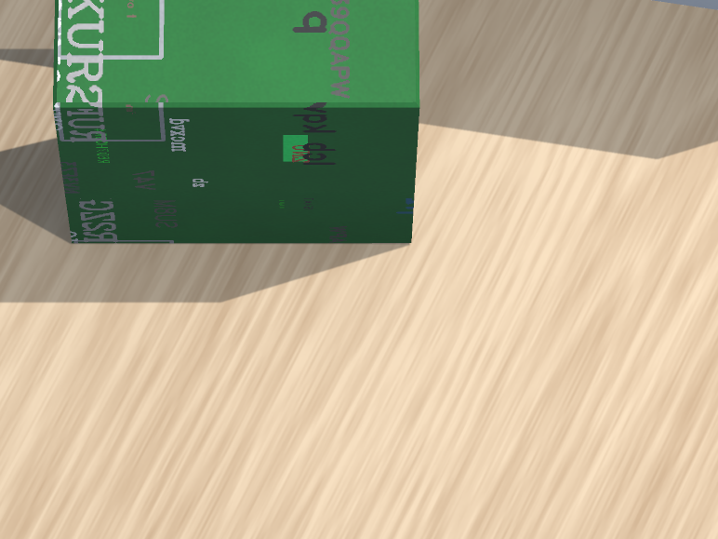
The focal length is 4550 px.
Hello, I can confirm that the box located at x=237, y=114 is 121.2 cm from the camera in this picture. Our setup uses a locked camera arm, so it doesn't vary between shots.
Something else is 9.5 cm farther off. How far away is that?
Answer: That comes to 130.7 cm.
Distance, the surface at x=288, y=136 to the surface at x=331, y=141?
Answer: I get 1.2 cm.
